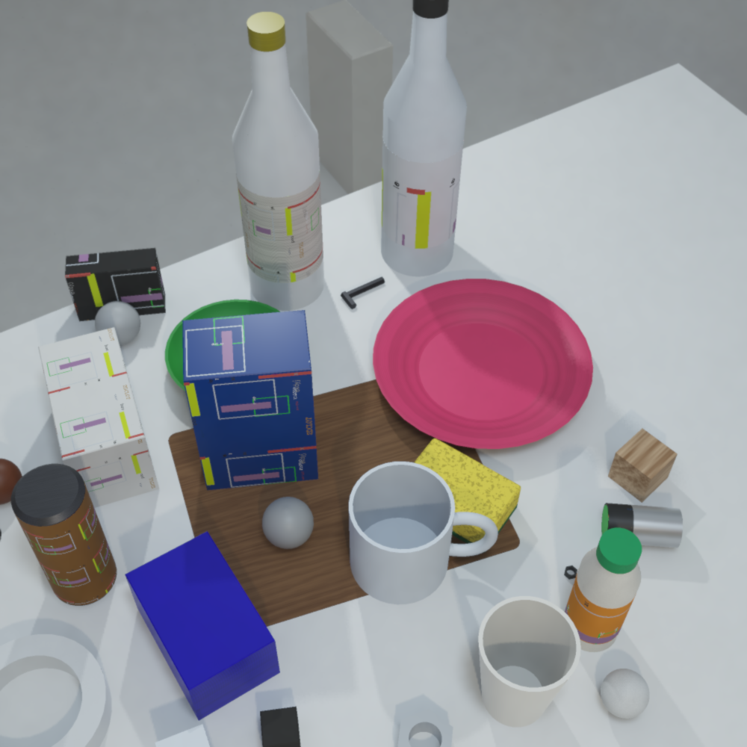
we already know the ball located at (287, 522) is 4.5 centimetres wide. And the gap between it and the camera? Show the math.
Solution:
Physical size ≈ 4.5 cm, as given
Opposite edges: (262, 522), (313, 522)
Size in the image = 313 - 262 = 51 px
Focal length ≈ 1050 px
Depth = focal length · physical size / size in the image = 1050 · 4.5 / 51 = 92.6 cm
